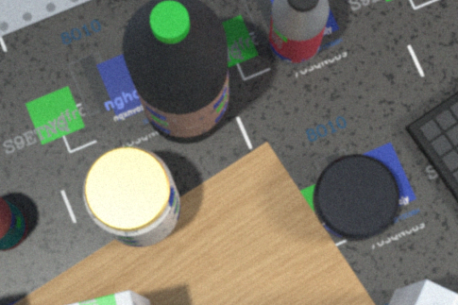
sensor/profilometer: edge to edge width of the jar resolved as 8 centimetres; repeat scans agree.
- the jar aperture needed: 8 centimetres
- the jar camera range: 105 centimetres
